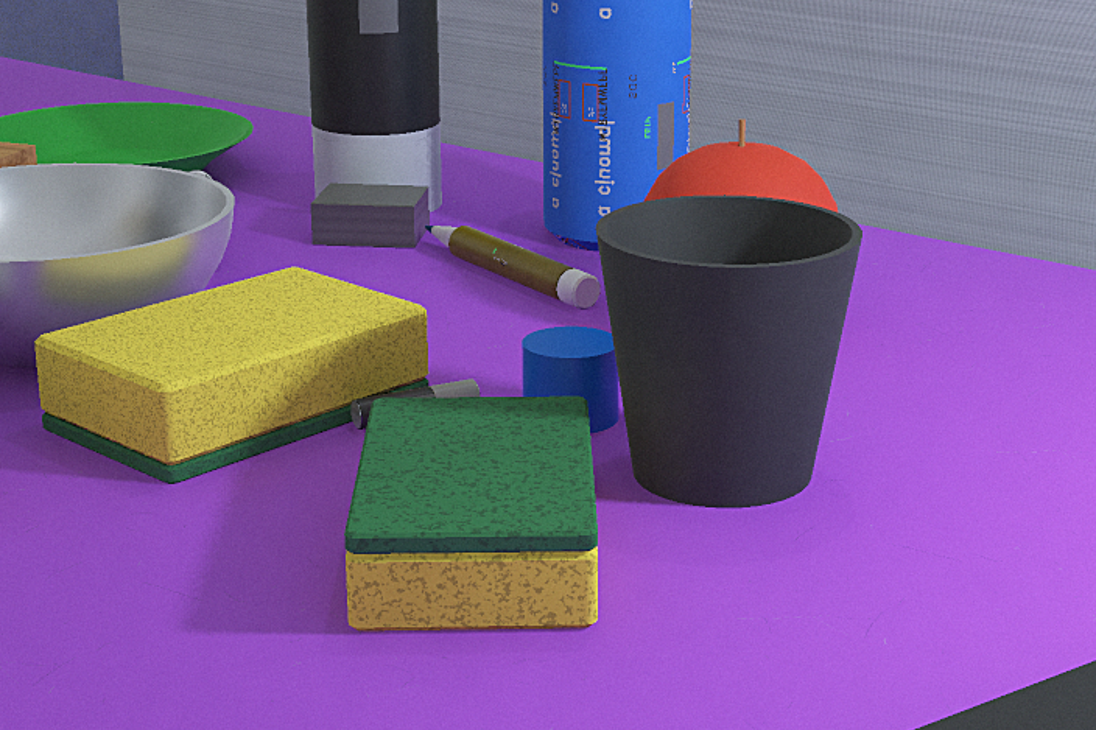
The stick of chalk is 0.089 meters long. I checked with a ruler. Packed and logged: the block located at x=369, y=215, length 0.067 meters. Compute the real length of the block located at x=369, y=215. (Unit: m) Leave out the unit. 0.067
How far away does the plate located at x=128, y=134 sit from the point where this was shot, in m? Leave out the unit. 1.336
